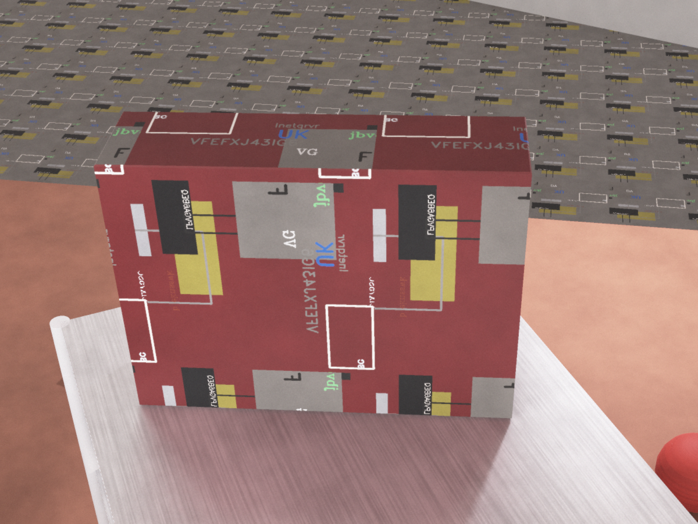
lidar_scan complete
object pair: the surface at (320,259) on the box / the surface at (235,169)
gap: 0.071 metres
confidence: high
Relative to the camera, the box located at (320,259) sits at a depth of 0.594 metres.
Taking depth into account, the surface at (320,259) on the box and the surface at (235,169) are 0.071 metres apart.
